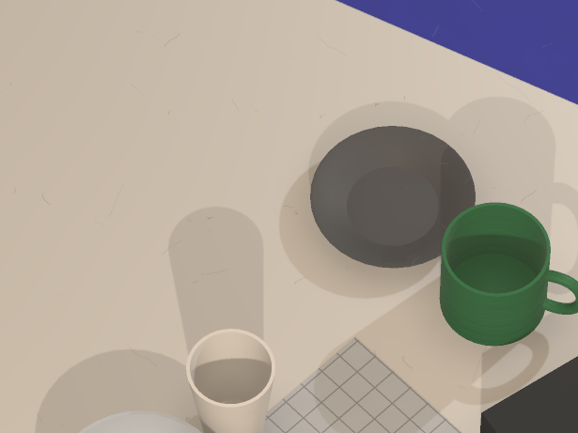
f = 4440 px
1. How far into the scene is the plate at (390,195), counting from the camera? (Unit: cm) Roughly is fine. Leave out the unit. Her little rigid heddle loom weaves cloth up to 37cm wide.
386
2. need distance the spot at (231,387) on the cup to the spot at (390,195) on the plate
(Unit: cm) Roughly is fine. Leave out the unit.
24
